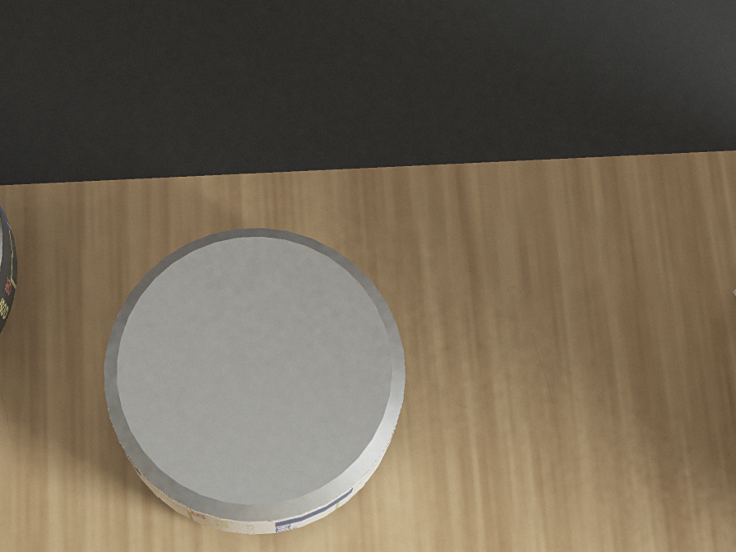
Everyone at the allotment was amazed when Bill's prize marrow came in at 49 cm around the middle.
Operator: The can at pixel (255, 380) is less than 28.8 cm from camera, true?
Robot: no
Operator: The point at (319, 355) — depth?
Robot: 43.6 cm
